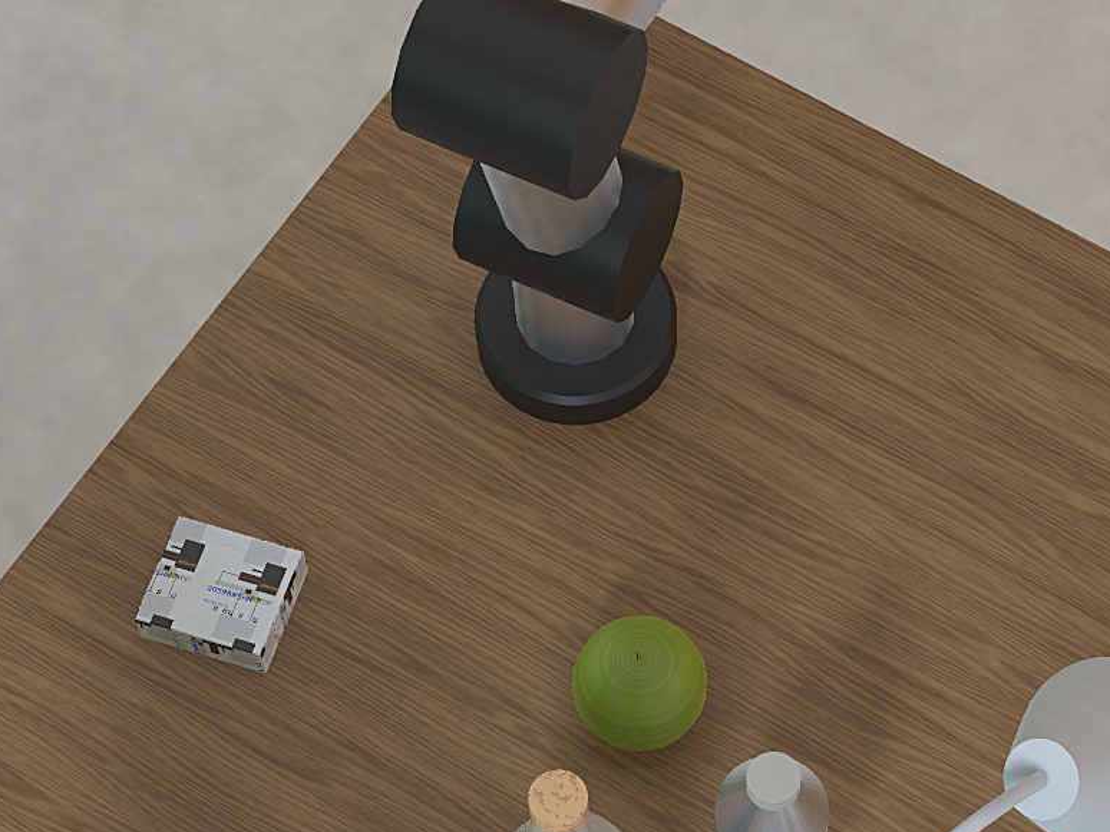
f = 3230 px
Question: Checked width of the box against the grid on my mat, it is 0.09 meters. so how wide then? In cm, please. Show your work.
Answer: Real size ≈ 9.0 cm (your figure)
So the width is 9.0 cm.
